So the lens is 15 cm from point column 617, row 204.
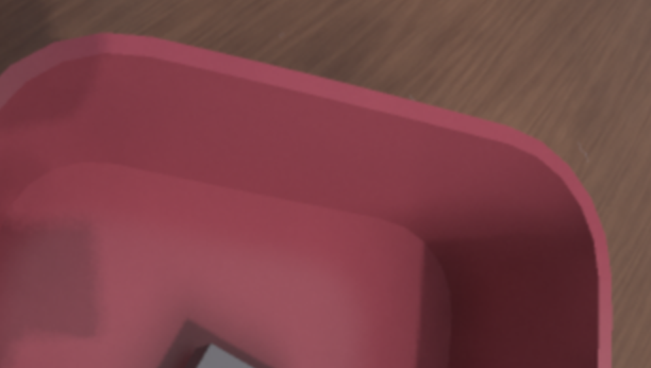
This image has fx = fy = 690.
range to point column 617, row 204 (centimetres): 15
